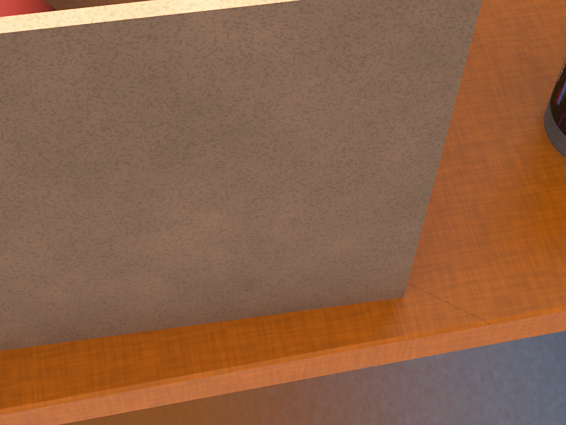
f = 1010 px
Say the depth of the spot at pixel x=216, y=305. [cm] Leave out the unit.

47.7

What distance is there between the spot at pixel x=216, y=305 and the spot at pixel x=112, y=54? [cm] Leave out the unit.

18.8

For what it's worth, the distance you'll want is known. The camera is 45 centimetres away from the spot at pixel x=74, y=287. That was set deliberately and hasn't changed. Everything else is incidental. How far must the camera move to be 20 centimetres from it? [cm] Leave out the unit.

25

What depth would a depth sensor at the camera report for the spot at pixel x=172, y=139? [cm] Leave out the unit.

36.6

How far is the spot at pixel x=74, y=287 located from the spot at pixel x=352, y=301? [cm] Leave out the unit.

14.1

